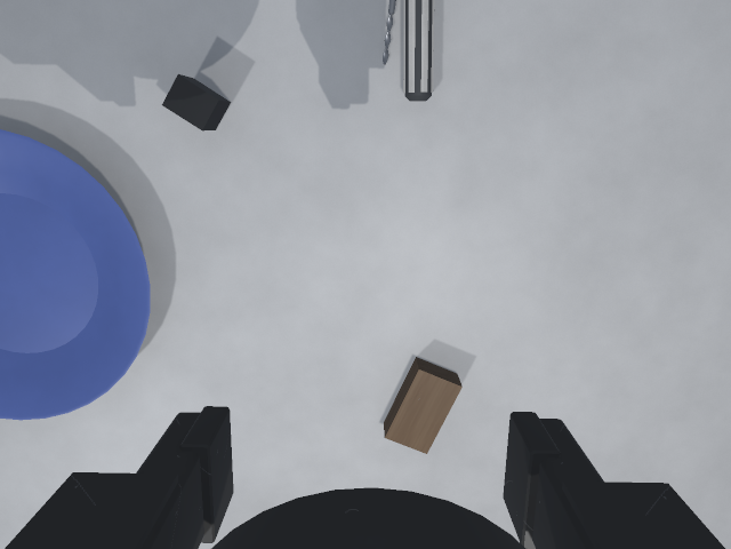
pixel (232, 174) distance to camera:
384 mm.
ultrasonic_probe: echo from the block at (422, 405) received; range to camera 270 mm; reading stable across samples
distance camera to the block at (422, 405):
270 mm.
